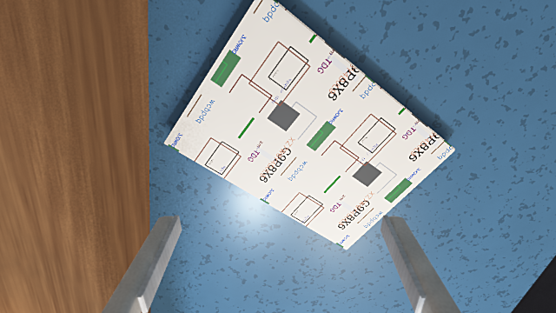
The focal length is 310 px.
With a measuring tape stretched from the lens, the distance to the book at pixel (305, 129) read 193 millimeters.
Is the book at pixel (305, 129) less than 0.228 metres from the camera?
Yep.
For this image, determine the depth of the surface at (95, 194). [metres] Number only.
0.226
